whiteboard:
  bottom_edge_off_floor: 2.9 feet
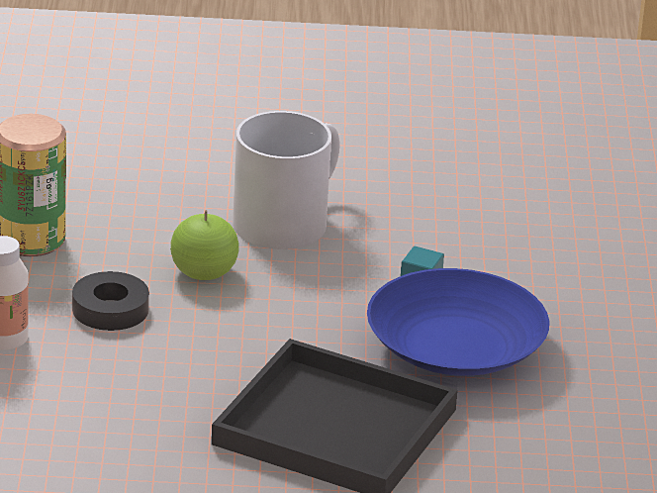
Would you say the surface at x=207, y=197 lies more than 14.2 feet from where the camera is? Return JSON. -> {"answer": false}
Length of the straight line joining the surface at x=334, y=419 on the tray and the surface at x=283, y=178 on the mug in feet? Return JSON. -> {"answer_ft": 1}
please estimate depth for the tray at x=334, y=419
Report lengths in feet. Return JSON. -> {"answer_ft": 8.8}
